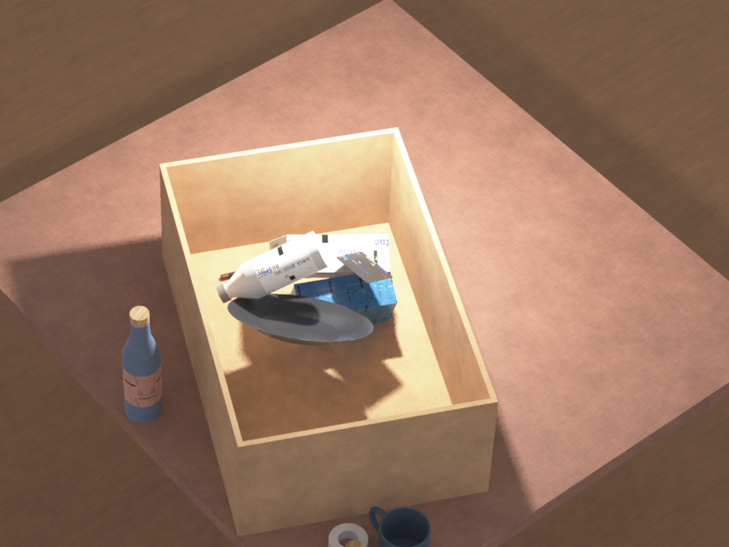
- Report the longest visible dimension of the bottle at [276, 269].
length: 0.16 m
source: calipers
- 0.16 m end to end.
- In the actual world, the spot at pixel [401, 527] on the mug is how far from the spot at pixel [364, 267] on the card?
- Straight line: 0.39 m.
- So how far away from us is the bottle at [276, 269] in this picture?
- The depth is 3.61 m.
